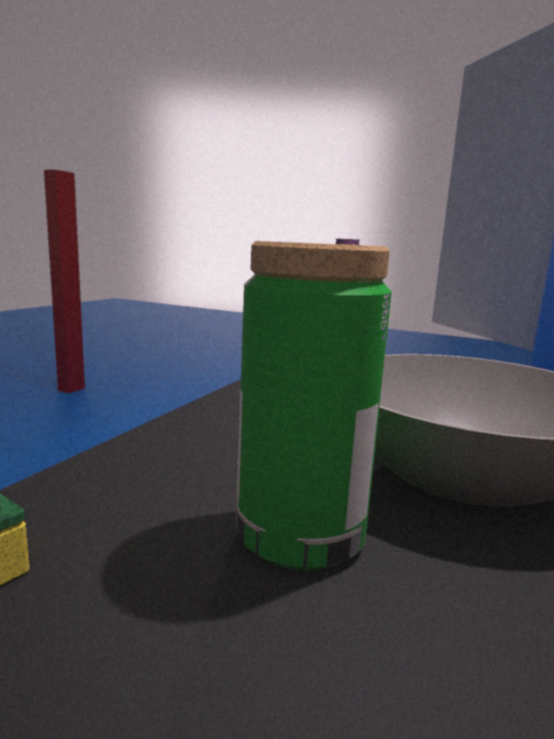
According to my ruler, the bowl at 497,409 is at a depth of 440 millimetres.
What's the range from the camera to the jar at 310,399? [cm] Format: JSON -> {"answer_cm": 23.3}
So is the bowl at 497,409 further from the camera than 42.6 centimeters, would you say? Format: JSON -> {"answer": true}
